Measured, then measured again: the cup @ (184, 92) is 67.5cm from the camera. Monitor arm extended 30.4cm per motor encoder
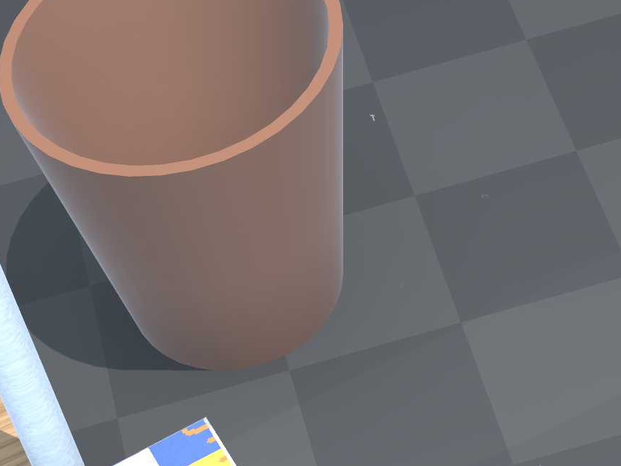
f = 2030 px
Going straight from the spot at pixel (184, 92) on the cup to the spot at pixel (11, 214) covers 9.3cm.
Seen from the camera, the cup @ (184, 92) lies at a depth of 67.5cm.
